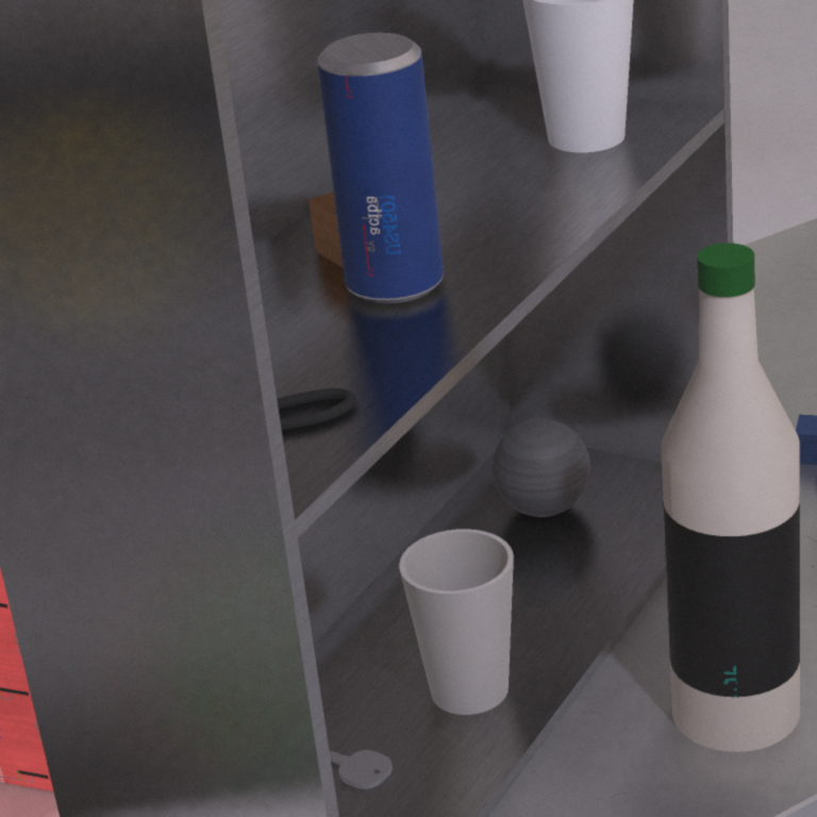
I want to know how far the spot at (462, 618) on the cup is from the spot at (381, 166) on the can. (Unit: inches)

The distance is about 11 in.

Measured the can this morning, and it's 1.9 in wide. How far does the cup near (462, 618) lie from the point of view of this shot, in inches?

42.8 in.

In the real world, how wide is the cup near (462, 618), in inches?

2.1 in

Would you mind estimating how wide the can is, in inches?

It's 1.9 in, as stated.

